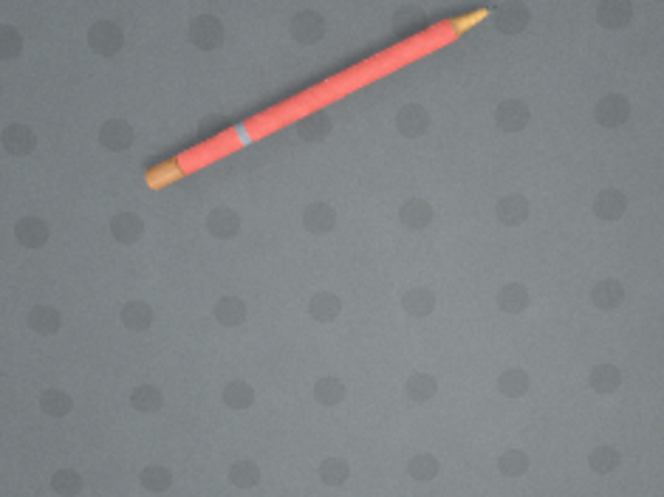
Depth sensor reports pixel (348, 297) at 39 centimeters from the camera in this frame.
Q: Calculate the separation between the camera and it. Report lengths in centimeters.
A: The depth is 39 centimeters.
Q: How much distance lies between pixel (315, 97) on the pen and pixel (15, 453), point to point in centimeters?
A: Straight line: 17.3 centimeters.
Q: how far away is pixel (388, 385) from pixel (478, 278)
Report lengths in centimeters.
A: 5.1 centimeters
